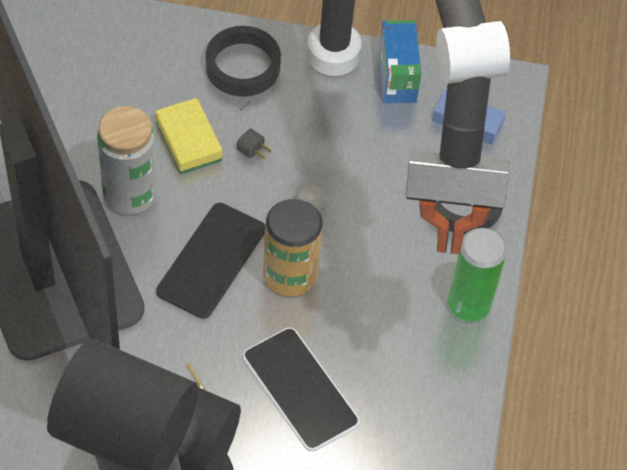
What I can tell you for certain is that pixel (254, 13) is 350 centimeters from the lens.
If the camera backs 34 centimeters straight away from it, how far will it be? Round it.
384 centimeters
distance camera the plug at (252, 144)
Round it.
216 centimeters
